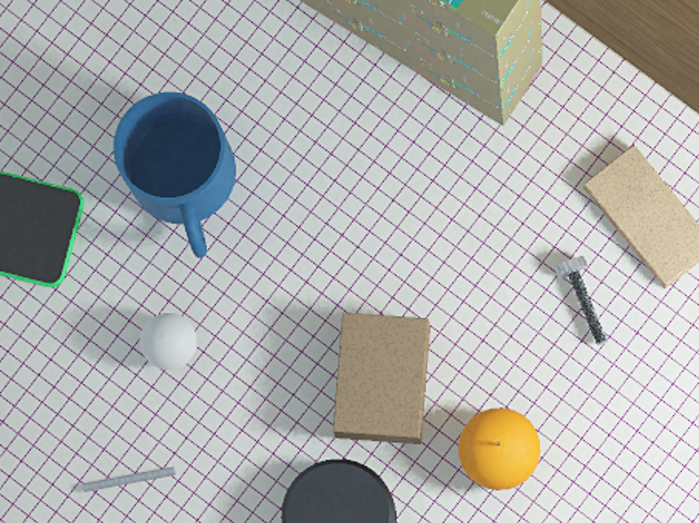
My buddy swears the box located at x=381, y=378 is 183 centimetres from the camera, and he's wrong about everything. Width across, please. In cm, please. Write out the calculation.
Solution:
Distance from the camera ~ 255.1 cm
Edge pixels: (338, 374), (425, 381)
Span in the image = sqrt((425 - 338)**2 + (381 - 374)**2) = 87 px
Focal length ~ 3430 px
Real span = distance from the camera * span in the image / focal length = 255.1 * 87 / 3430 = 6.5 cm
